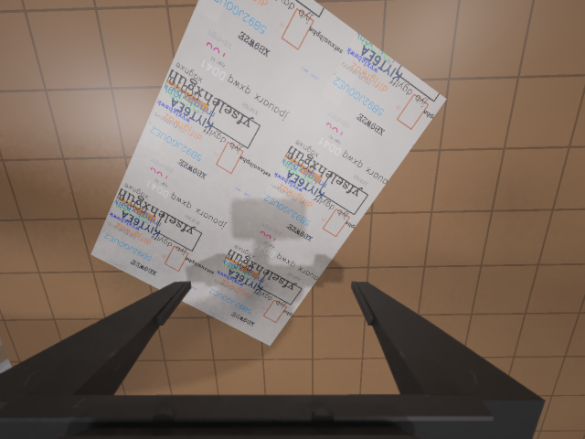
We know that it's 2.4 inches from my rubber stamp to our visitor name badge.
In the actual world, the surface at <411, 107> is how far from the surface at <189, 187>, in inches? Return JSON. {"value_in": 8.3}
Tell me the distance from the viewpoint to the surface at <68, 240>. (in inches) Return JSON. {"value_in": 9.5}
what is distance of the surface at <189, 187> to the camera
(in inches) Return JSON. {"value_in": 8.9}
